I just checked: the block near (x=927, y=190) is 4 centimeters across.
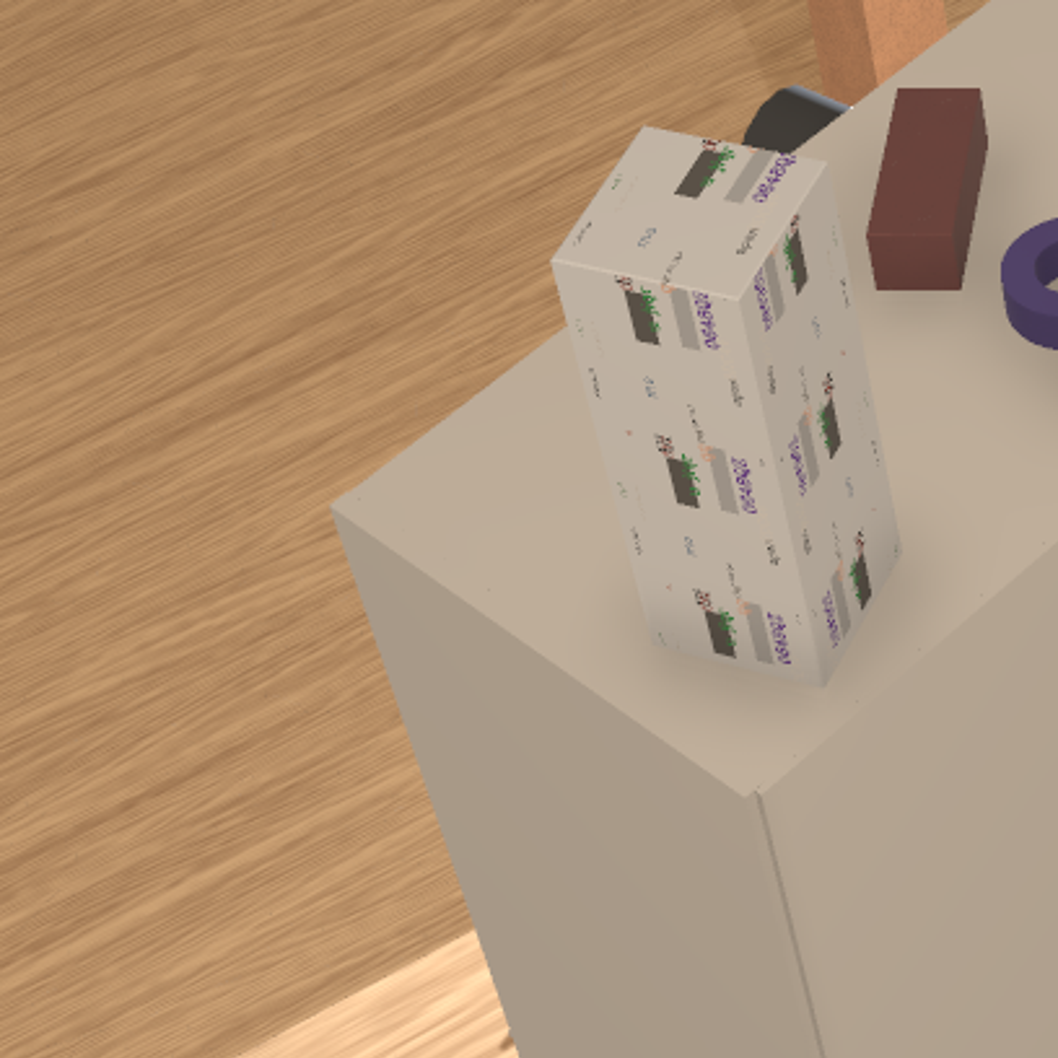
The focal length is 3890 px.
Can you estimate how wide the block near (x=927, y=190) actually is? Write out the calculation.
Actual size ≈ 4.0 cm (given)
So the width is 4.0 cm.
